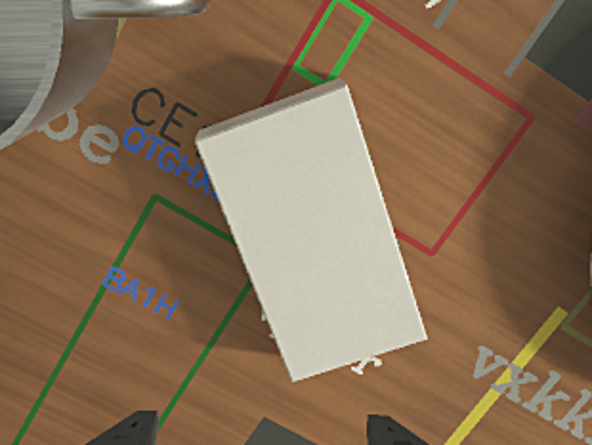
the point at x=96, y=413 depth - 0.311 m
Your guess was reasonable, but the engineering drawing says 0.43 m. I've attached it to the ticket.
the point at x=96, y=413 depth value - 0.43 m
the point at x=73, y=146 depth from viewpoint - 0.38 m
